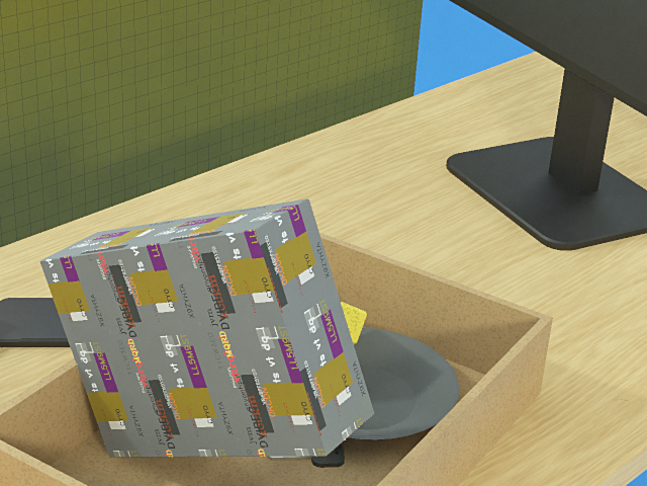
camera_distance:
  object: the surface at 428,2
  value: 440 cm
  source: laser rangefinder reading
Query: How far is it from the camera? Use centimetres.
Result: 440 cm.
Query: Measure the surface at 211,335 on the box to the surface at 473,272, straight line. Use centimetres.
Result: 47 cm.
